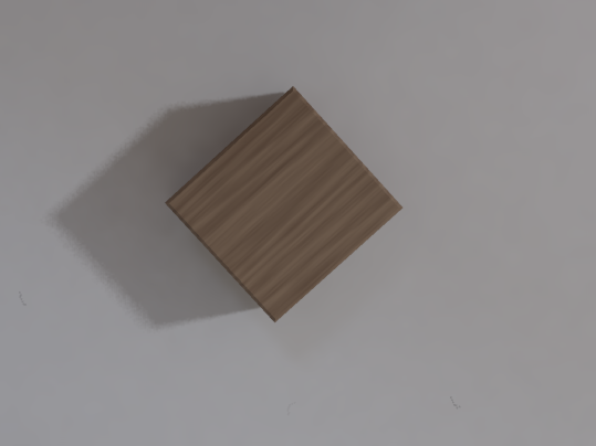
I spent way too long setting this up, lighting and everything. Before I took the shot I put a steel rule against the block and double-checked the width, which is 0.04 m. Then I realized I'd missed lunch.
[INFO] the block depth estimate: 0.19 m
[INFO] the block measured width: 0.04 m
